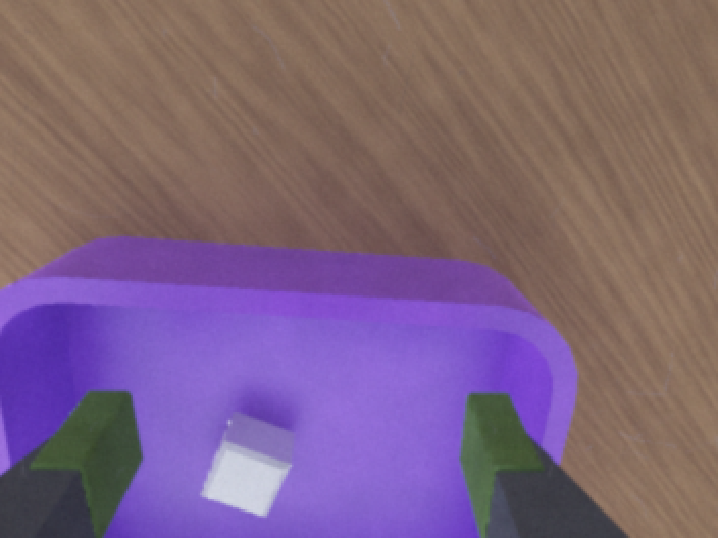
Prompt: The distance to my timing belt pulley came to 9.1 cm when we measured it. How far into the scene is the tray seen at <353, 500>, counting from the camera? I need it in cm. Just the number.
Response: 17.3

